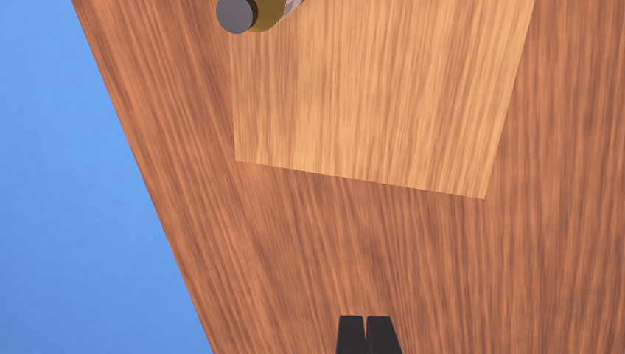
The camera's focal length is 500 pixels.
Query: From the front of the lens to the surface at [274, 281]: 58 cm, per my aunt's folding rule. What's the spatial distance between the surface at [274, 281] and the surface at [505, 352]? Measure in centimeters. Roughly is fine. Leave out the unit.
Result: 27
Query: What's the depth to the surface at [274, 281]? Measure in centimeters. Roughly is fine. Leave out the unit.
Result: 58
